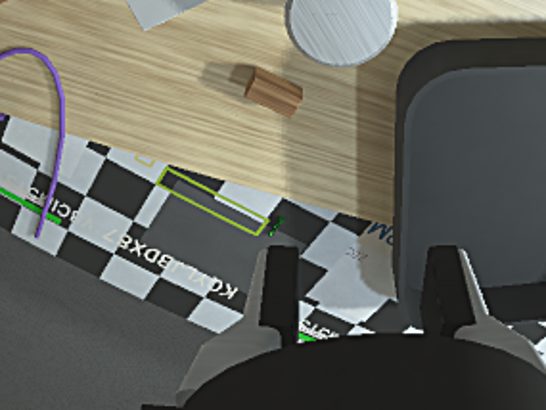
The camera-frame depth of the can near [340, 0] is 383 mm.
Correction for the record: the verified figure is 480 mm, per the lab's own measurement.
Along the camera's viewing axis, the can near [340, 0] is 480 mm out.
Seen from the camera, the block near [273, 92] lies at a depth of 653 mm.
